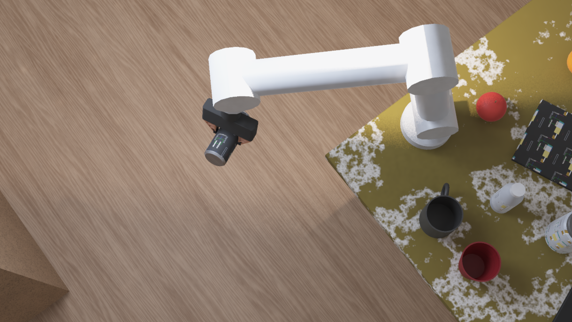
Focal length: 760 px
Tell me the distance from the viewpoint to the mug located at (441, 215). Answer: 1.75 metres.
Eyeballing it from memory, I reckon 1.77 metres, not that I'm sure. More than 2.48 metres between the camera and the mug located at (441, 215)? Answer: No.
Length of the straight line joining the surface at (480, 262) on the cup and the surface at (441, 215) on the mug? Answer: 0.14 metres.
